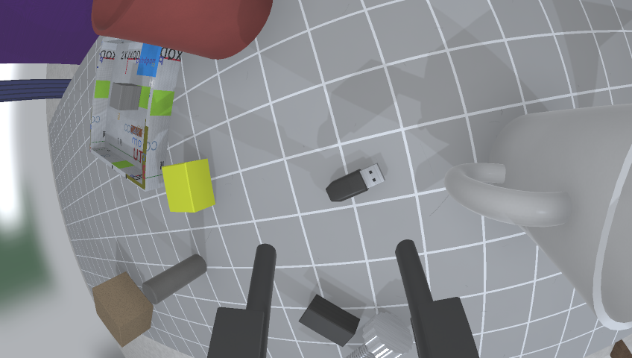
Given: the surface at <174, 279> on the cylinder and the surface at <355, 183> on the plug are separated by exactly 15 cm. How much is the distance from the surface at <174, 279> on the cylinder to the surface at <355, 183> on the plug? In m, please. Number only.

0.15

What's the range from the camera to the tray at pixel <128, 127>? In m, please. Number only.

0.209

